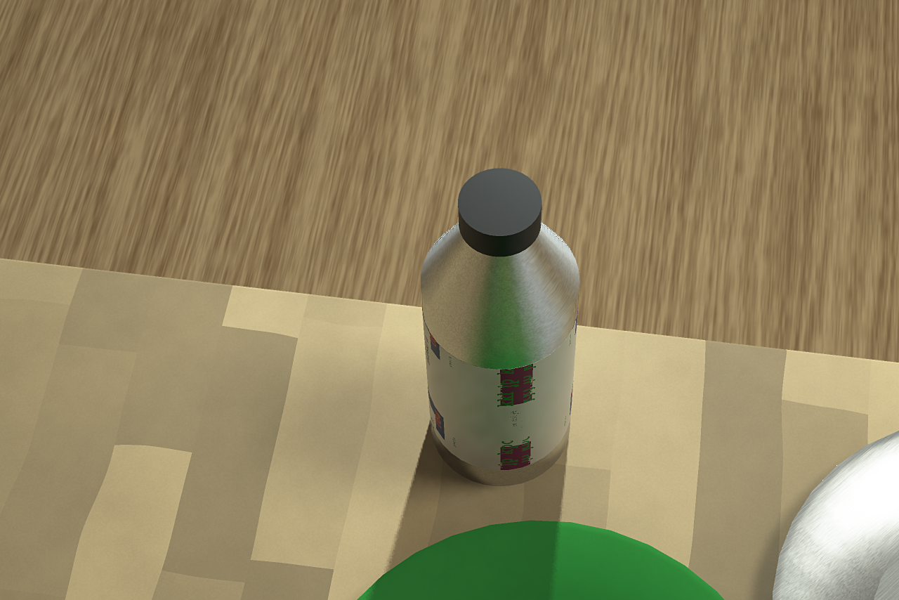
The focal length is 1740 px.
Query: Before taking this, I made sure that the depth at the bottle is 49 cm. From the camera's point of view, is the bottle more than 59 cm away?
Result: No.
